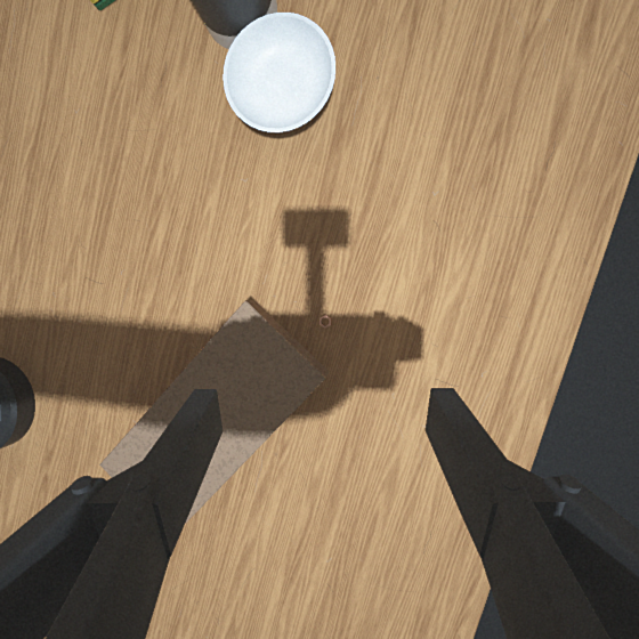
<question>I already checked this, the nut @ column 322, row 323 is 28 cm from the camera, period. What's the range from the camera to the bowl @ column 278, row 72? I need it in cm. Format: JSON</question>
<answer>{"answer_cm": 27}</answer>
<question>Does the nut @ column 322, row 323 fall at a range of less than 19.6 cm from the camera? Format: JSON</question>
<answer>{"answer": false}</answer>
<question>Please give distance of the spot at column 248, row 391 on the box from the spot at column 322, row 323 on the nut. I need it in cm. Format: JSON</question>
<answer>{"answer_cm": 8.3}</answer>
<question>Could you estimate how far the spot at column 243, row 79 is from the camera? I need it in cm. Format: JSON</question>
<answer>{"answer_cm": 27}</answer>
